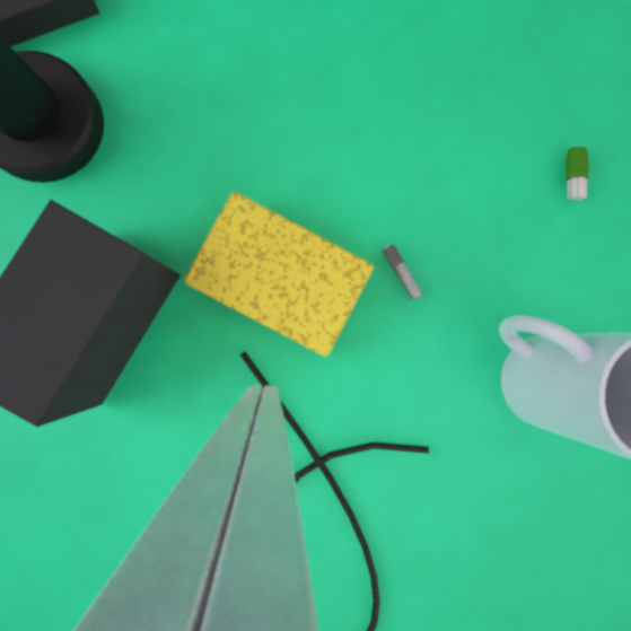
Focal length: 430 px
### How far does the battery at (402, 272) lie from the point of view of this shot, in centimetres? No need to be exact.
32 cm

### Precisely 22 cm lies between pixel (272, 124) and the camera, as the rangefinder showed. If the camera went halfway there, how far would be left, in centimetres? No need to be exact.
11 cm

